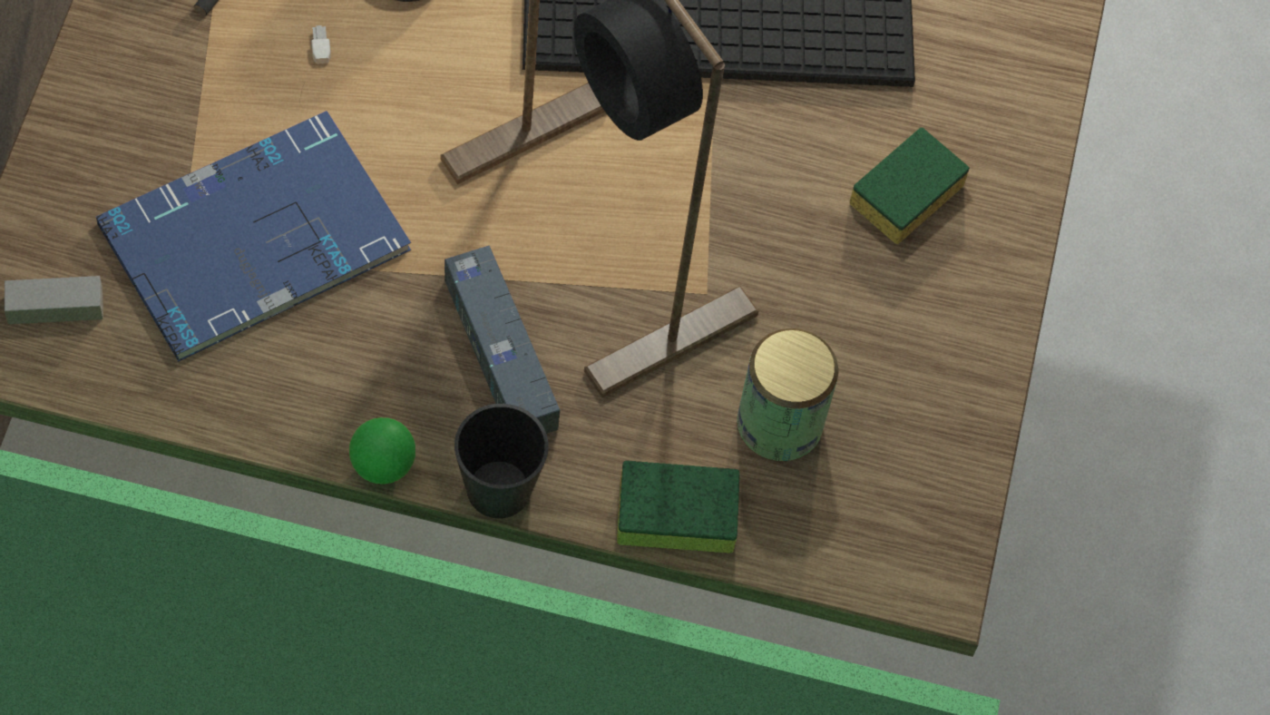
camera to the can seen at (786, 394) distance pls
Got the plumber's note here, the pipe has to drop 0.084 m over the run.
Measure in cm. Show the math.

Real size ≈ 7.2 cm
Edges: (744, 384), (829, 405)
Apparent size = sqrt((829 - 744)^2 + (405 - 384)^2) = 88 px
Focal length ≈ 2850 px
Depth = focal length * real size / apparent size = 2850 * 7.2 / 88 = 233.2 cm
